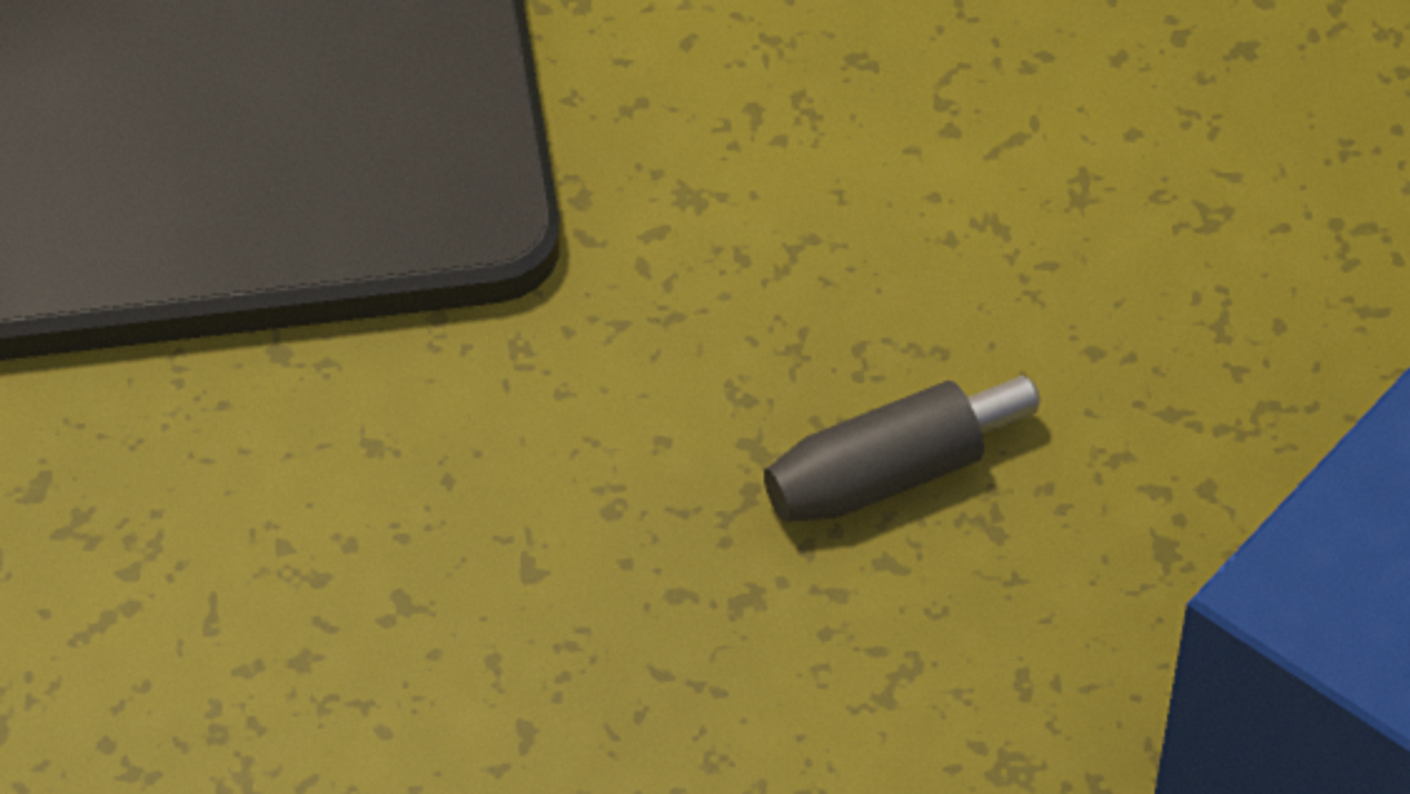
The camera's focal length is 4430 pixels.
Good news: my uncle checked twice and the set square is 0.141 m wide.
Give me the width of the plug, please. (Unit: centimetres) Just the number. 1.2
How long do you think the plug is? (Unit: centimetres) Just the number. 4
